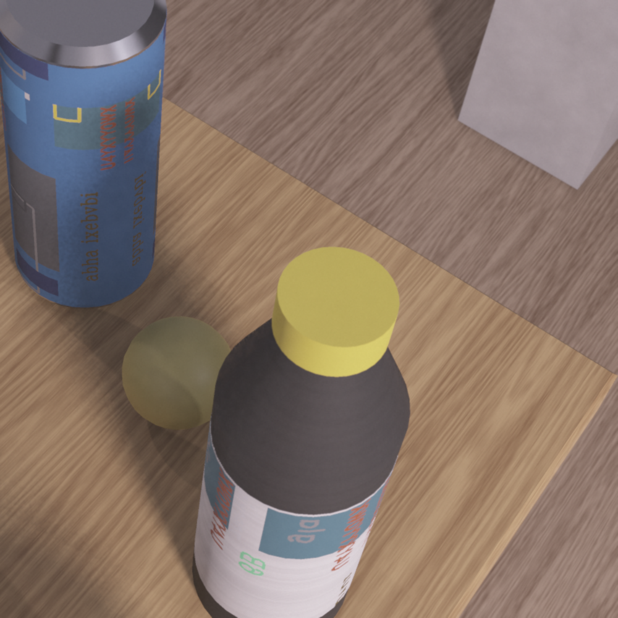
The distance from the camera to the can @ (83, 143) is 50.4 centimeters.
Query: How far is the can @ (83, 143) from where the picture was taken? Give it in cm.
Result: It's 50.4 cm, as stated.
